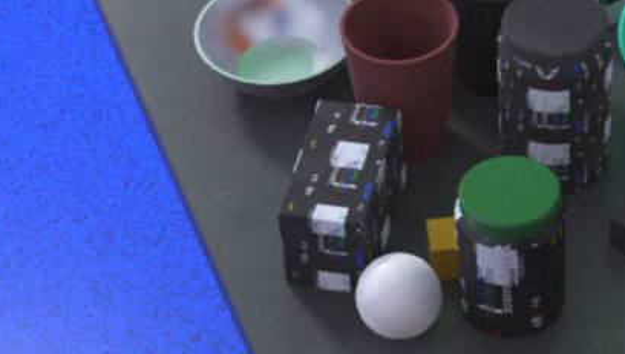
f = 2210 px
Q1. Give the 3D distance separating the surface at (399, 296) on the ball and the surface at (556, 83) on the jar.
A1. about 0.19 metres

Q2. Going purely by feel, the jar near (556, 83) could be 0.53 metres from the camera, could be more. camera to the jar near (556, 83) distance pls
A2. about 1.56 metres

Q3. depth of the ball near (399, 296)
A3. about 1.51 metres

